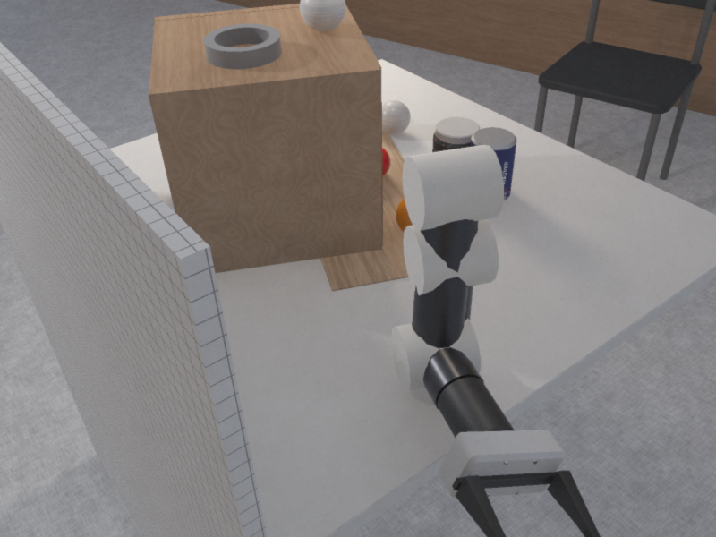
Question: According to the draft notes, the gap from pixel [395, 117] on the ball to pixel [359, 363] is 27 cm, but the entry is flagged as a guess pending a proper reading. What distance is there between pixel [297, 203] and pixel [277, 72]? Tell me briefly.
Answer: The Euclidean distance from pixel [297, 203] to pixel [277, 72] measures 19 cm.

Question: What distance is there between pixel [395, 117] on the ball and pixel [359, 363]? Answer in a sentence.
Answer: From pixel [395, 117] on the ball to pixel [359, 363] it is 60.6 cm.

